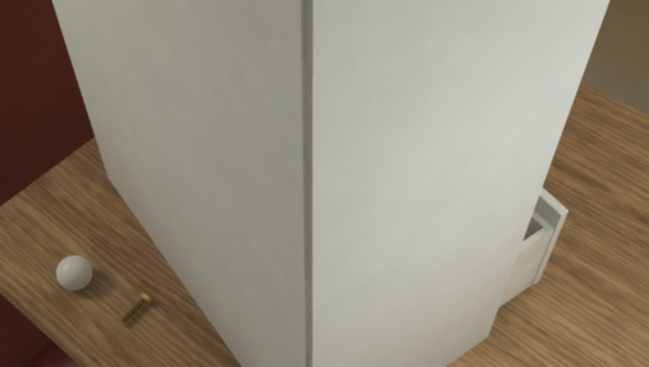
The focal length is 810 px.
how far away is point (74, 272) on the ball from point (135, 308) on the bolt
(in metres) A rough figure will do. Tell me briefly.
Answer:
Approximately 0.09 metres.
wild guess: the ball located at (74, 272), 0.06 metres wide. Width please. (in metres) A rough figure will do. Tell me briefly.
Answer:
Approximately 0.04 metres.
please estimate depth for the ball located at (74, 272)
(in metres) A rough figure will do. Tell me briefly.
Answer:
Depth: 0.98 metres.
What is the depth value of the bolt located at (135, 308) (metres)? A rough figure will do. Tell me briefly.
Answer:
About 0.99 metres from the camera.
